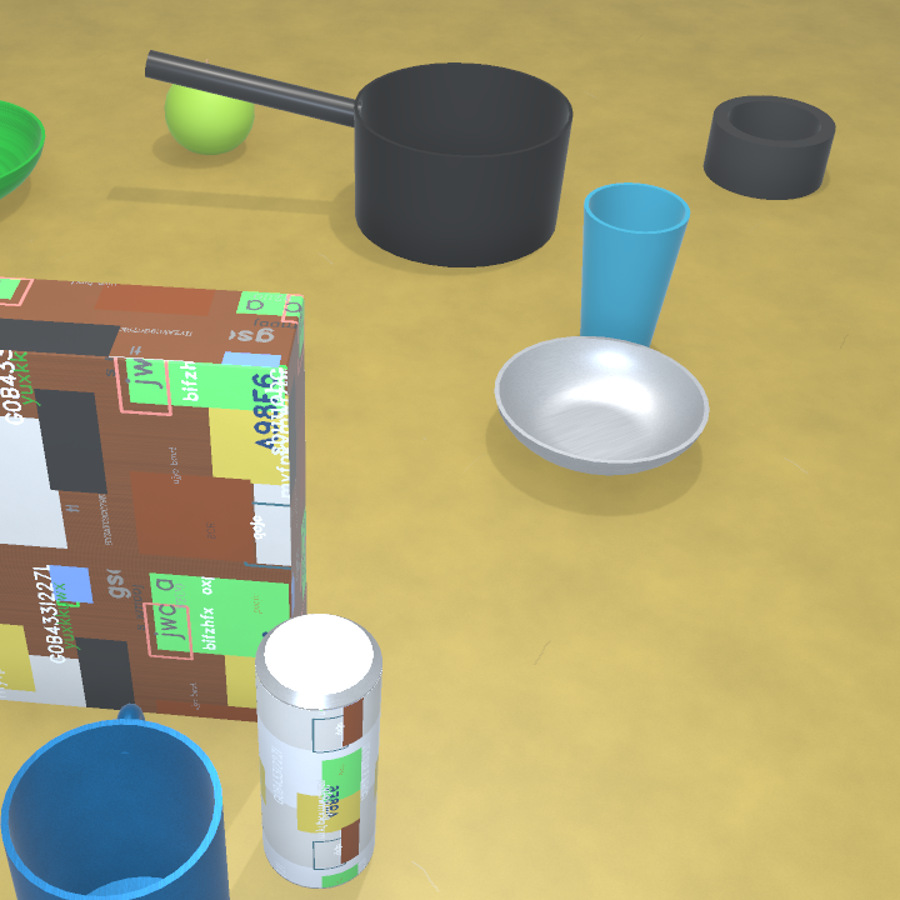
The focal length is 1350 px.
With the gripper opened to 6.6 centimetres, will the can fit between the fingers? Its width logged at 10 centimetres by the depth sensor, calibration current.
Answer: No
